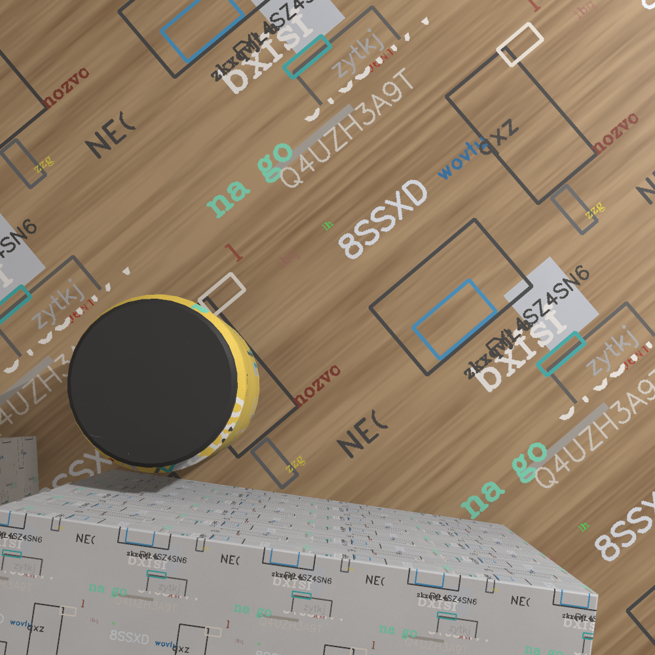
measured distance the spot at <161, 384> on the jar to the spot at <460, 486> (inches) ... 9
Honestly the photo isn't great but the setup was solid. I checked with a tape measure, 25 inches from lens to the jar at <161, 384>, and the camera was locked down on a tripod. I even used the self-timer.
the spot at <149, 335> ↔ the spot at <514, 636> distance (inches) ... 9
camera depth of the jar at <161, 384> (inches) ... 25
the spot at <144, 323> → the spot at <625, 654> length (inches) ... 14
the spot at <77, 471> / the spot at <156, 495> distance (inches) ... 6
